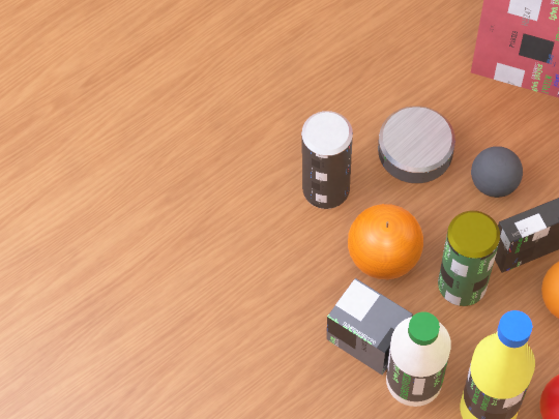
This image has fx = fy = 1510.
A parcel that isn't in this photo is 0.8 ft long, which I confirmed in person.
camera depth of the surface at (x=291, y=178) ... 5.6 ft
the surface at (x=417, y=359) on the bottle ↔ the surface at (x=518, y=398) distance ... 0.3 ft
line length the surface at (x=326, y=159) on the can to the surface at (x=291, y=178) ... 0.4 ft
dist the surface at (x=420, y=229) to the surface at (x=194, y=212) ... 0.8 ft
